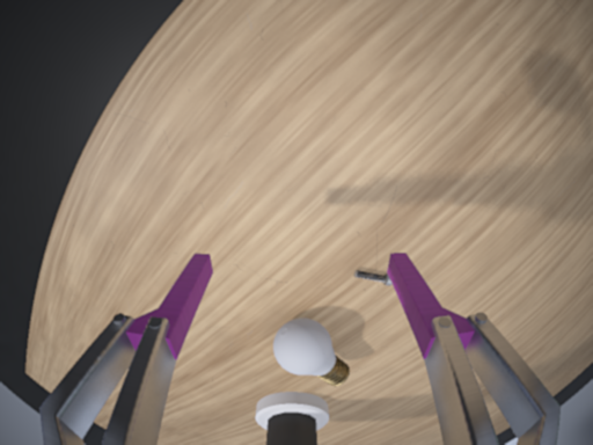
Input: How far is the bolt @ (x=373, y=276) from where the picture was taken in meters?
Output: About 0.213 meters.
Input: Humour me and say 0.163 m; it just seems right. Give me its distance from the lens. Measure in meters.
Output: Roughly 0.213 meters from the viewpoint.
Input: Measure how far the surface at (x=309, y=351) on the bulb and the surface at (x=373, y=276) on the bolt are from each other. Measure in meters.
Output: They're about 0.075 meters apart.
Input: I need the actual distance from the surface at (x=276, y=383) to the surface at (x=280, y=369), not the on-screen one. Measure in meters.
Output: About 0.028 meters.
